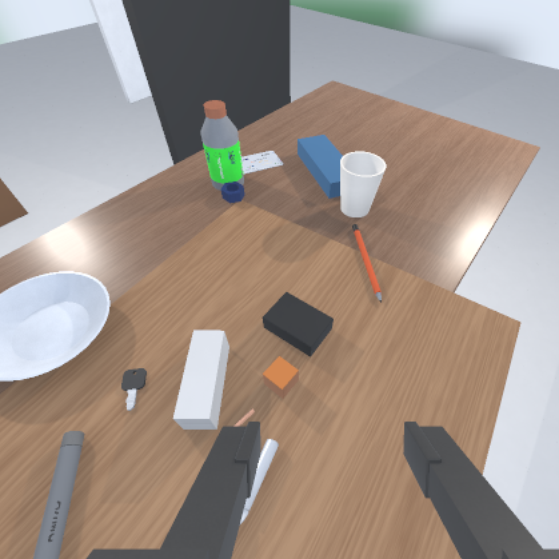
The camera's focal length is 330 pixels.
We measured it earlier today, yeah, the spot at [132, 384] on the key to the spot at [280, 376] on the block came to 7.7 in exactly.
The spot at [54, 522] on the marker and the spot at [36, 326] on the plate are 10.8 in apart.
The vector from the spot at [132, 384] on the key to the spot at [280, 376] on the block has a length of 7.7 in.
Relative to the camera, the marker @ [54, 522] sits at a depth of 12.9 in.
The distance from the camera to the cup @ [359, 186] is 22.9 in.
